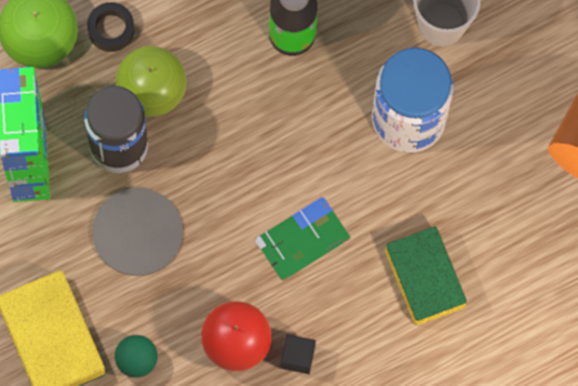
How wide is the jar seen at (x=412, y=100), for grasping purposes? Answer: 0.08 m
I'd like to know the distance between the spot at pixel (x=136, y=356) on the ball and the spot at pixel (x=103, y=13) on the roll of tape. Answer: 0.38 m
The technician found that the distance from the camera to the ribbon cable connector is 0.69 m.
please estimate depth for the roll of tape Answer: 3.08 m
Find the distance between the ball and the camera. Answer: 2.94 m
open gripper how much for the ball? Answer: 0.04 m
